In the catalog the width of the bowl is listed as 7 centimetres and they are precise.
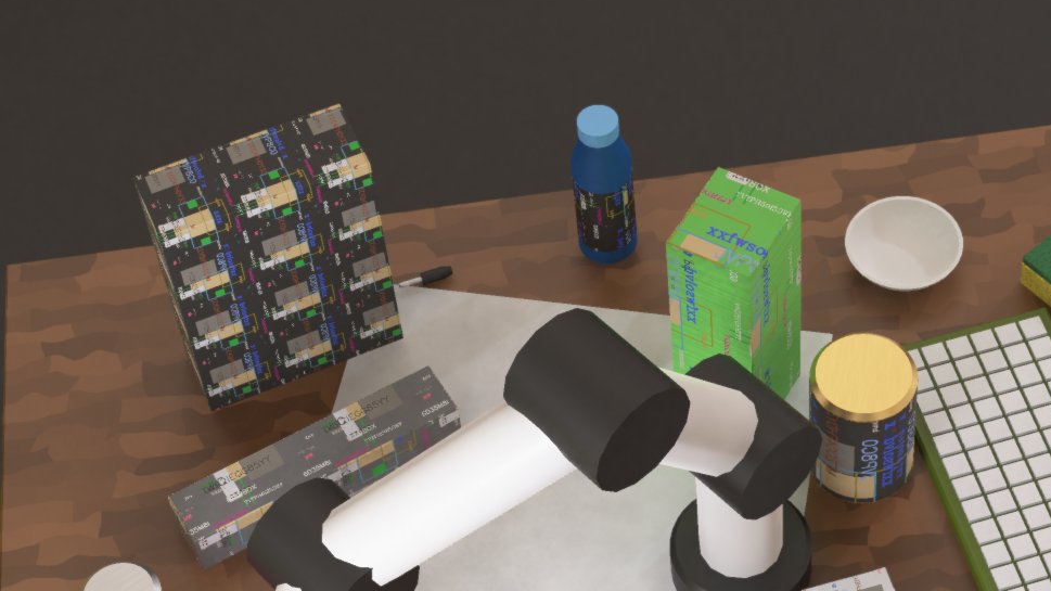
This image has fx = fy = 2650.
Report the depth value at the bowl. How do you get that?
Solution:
Actual size: about 7.0 cm (your figure)
Endpoints: (845, 243), (962, 243)
Size in the image = 962 - 845 = 117 px
Distance from the camera = focal length * actual size / size in the image = 2650 * 7.0 / 117 = 158.5 cm
